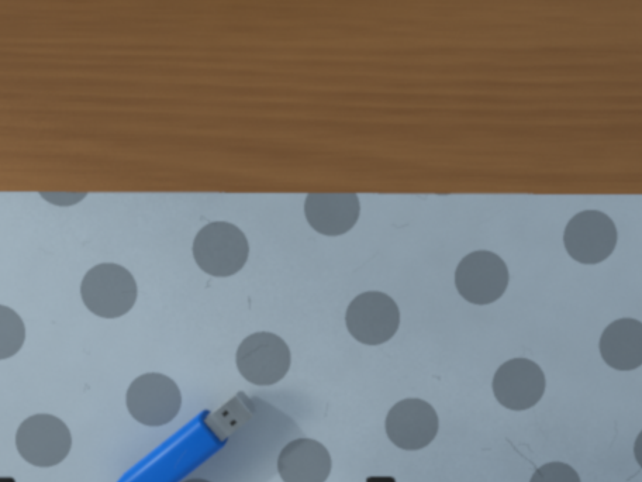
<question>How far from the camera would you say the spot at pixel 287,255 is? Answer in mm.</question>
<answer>approx. 154 millimeters</answer>
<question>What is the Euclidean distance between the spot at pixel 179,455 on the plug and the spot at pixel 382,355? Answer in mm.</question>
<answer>approx. 65 millimeters</answer>
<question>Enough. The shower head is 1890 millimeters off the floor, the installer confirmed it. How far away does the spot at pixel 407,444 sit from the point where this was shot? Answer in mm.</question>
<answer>approx. 155 millimeters</answer>
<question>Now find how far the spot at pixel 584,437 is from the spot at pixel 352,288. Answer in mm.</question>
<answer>approx. 87 millimeters</answer>
